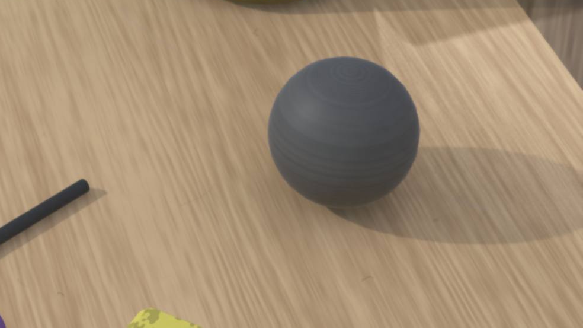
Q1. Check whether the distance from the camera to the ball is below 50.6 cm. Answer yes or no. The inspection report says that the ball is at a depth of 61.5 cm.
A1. no

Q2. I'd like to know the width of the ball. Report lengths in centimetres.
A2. 5.3 cm

